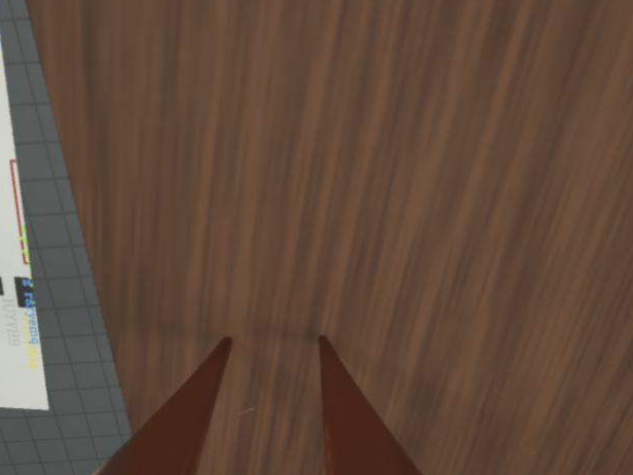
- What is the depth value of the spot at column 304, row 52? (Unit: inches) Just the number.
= 4.2
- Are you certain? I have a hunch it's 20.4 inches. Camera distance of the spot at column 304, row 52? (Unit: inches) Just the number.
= 4.2
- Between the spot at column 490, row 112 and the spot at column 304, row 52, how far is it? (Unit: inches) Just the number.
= 2
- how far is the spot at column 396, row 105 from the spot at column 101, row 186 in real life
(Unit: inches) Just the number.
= 3.2
